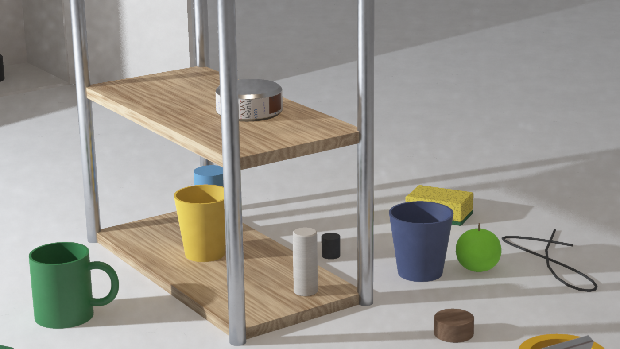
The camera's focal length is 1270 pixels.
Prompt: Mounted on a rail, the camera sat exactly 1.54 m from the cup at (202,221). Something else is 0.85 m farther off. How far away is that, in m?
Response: 2.39 m.

